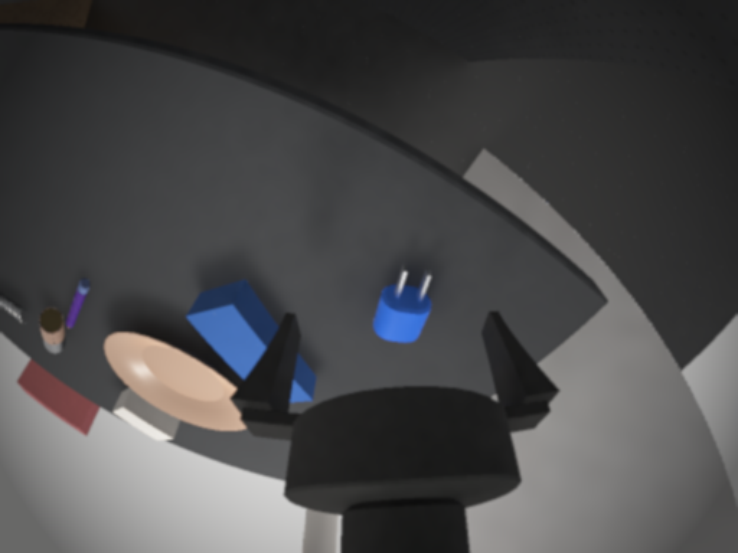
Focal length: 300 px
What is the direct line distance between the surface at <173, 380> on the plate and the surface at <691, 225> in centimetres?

roughly 233.4 cm

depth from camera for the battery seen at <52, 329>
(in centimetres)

roughly 19.5 cm

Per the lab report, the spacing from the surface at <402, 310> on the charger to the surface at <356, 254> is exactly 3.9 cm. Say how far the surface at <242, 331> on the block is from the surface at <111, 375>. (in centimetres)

roughly 30.5 cm

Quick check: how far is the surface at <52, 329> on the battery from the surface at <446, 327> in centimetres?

roughly 40 cm

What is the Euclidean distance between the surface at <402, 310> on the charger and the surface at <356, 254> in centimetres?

3.9 cm

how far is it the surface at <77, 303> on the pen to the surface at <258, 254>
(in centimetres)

roughly 21.2 cm

